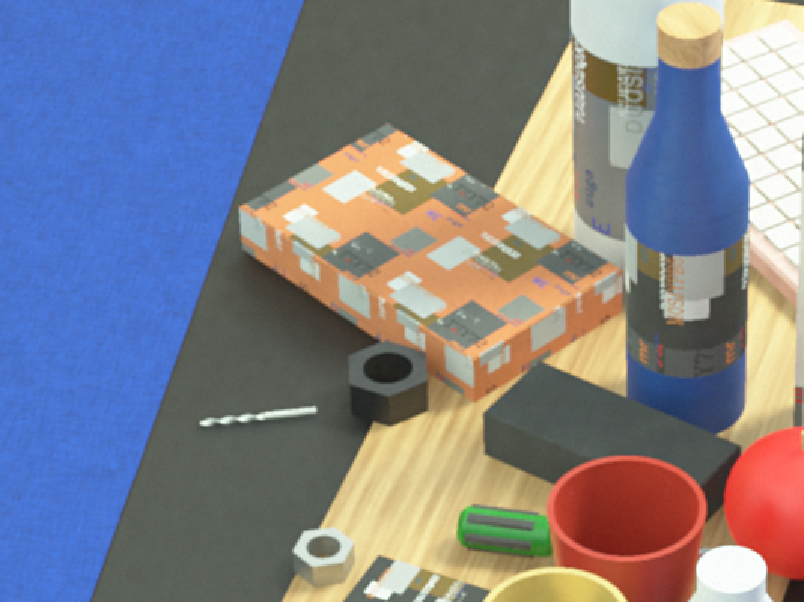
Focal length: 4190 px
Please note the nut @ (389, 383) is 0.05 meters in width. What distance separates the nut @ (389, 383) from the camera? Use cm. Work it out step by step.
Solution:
Real size = 5.0 cm (from the question)
Opposite edges: (349, 385), (426, 382)
Apparent size = √((426 − 349)² + (385 − 382)²) = 77 px
Depth = focal length × real size / apparent size = 4190 × 5.0 / 77 = 272.1 cm
